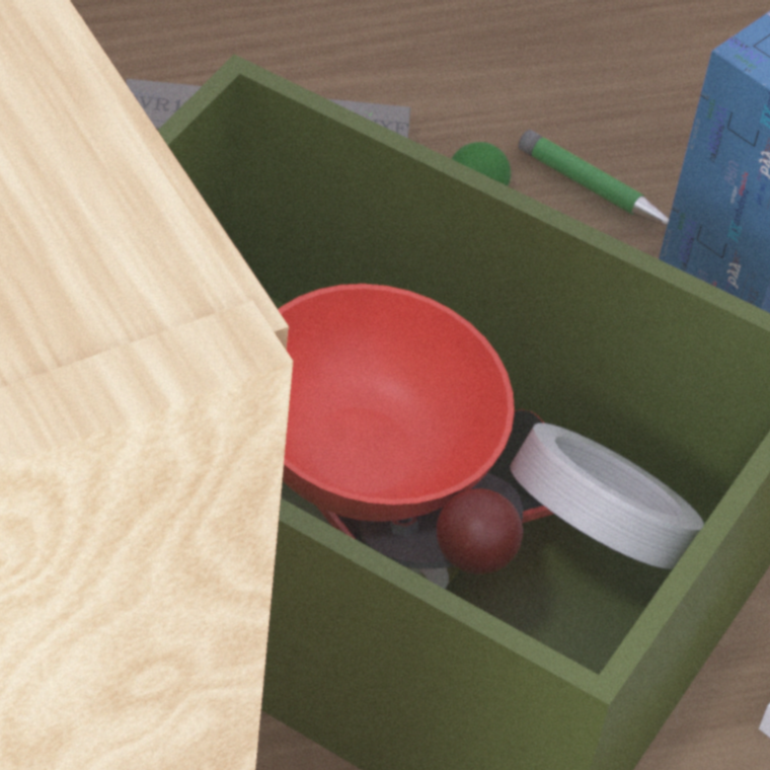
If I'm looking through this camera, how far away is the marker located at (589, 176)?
1.56 meters.
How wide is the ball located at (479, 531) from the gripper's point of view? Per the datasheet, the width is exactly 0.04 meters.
0.04 meters.
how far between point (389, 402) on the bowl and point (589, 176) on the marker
0.29 meters.
